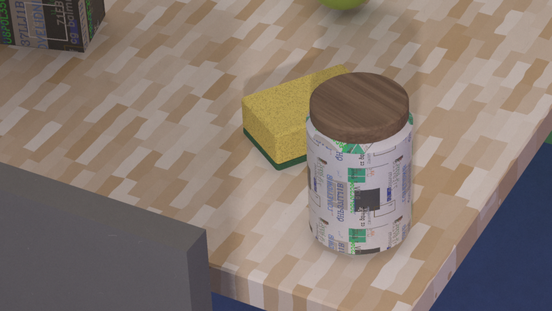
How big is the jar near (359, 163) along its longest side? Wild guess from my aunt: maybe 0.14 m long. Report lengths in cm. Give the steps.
Distance from the camera ~ 133.1 cm
Edge pixels: (359, 72), (359, 255)
Size in pixels = 255 - 72 = 183 px
Focal length ~ 1760 px
Physical size = distance from the camera * size in pixels / focal length = 133.1 * 183 / 1760 = 13.8 cm
